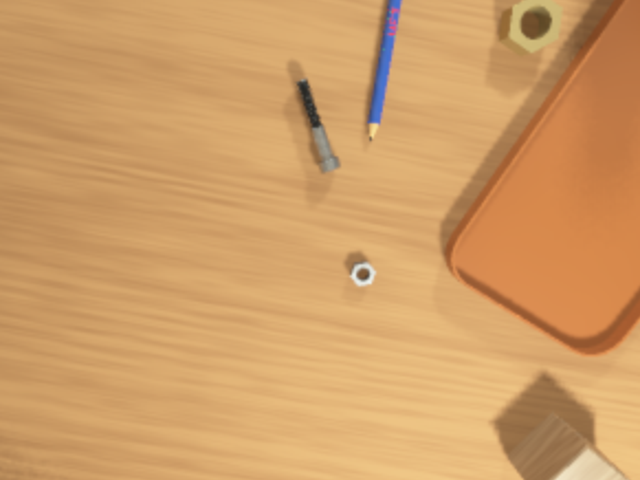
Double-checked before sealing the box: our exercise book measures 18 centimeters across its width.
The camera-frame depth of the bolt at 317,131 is 39.5 centimeters.
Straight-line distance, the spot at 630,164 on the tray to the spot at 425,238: 15 centimeters.
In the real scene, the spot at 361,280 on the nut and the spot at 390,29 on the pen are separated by 17.3 centimeters, point to point.
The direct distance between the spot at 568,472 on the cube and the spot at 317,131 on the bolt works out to 30.2 centimeters.
